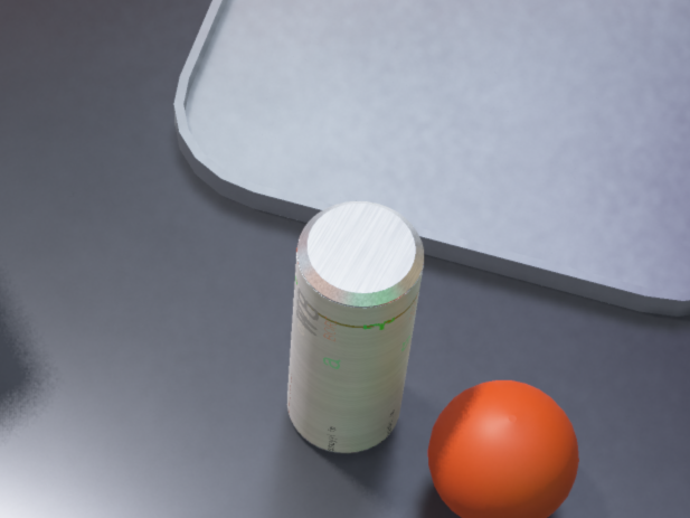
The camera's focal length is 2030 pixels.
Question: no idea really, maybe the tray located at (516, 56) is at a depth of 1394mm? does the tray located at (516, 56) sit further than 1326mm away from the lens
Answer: No.

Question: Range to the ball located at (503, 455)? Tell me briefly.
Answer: The distance from the camera to the ball located at (503, 455) is 873mm.

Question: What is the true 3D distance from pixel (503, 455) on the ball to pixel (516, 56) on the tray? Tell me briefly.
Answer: The straight-line distance between pixel (503, 455) on the ball and pixel (516, 56) on the tray is 279mm.

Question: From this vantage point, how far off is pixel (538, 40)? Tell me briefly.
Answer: Pixel (538, 40) is at a depth of 1082mm.

